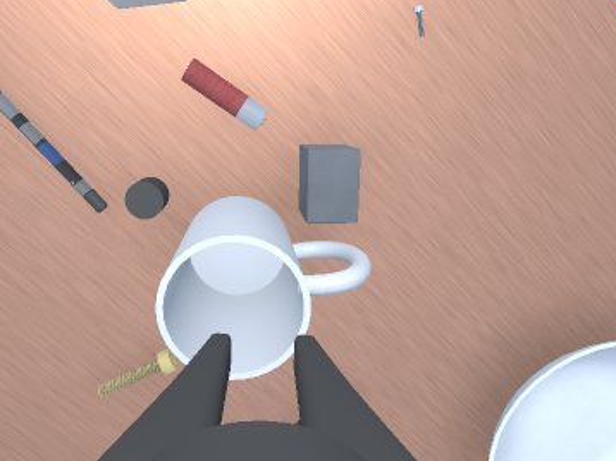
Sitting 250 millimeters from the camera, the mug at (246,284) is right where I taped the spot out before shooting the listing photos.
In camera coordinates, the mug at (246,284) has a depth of 250 millimeters.
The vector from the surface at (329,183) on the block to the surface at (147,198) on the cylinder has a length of 84 millimeters.
